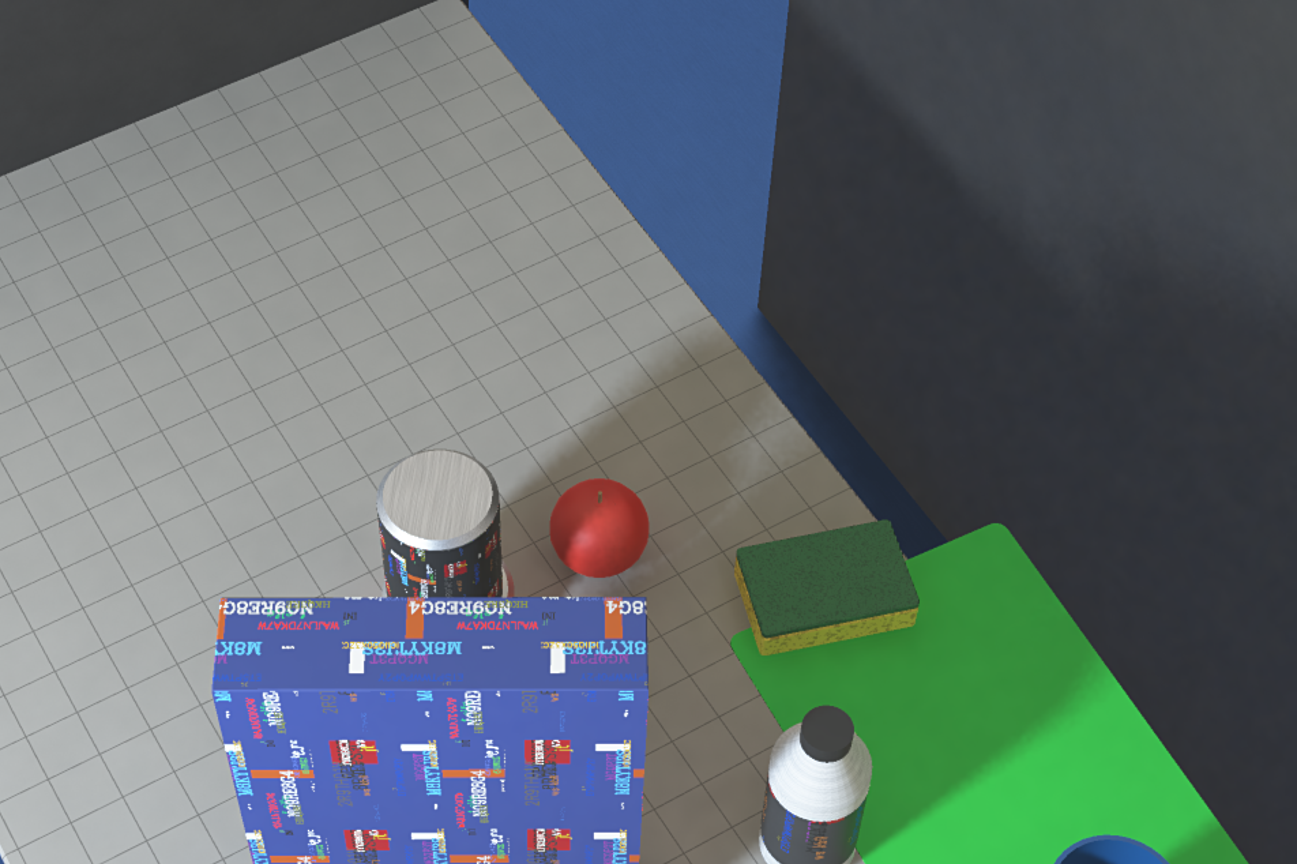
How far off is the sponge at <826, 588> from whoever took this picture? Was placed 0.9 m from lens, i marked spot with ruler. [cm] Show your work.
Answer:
Depth = 90.0 cm (from the question)
No estimate is needed, so the answer is 90.0 cm.
